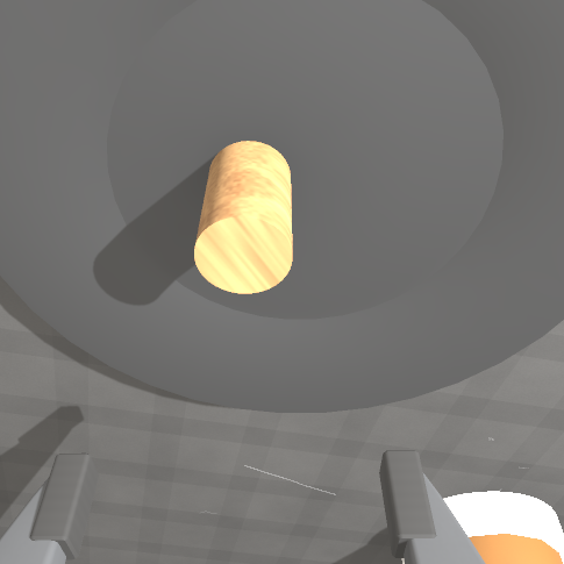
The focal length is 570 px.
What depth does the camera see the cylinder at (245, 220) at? The range from the camera to the cylinder at (245, 220) is 5.5 inches.
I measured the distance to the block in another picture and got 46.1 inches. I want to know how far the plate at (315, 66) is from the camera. The plate at (315, 66) has a depth from the camera of 6.1 inches.
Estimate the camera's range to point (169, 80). The distance between the lens and point (169, 80) is 6.2 inches.
